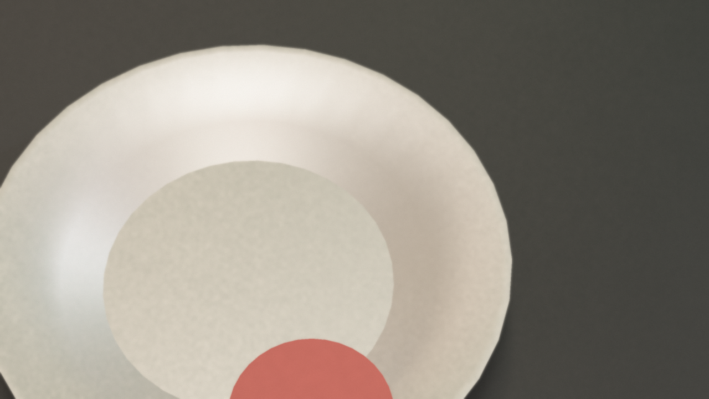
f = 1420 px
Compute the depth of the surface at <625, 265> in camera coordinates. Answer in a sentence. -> Measured from the camera, the surface at <625, 265> is 18.8 inches away.
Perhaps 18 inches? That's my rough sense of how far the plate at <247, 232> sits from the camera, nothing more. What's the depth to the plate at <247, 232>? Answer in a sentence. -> The distance from the camera to the plate at <247, 232> is 18.7 inches.
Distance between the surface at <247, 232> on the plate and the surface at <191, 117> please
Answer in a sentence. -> Between the surface at <247, 232> on the plate and the surface at <191, 117>, the distance is 1.9 inches.
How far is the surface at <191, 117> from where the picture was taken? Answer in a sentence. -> The z-distance from the camera to the surface at <191, 117> is 19.4 inches.
